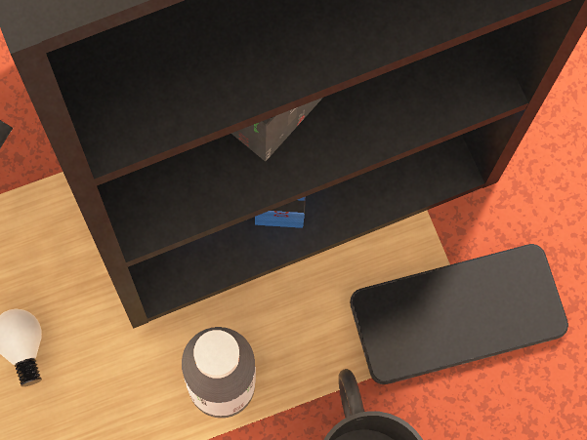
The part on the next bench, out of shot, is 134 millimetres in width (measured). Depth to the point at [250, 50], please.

777 millimetres

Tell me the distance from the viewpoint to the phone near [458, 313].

1147 millimetres

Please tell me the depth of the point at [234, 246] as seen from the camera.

1151 millimetres

